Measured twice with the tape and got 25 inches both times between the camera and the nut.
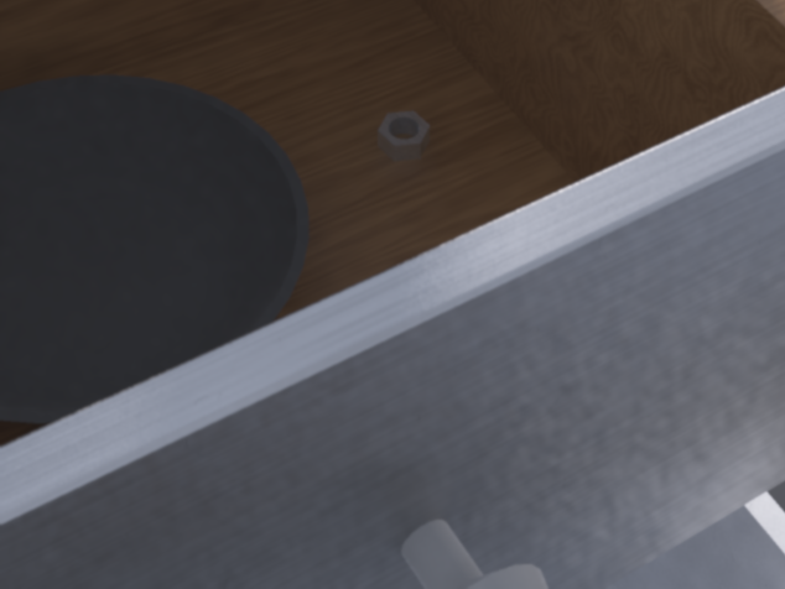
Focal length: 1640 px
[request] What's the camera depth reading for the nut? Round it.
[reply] 25 inches.
